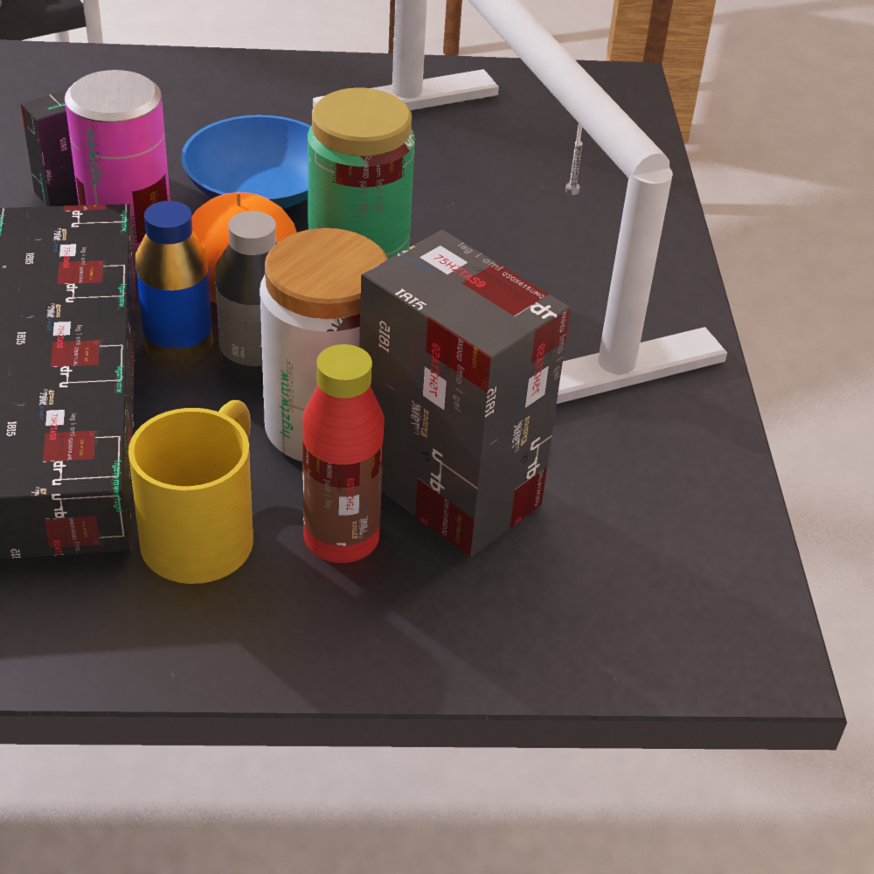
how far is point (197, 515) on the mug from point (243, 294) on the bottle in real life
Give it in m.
Approx. 0.181m
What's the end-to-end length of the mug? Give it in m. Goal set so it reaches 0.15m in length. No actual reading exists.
Approx. 0.101m
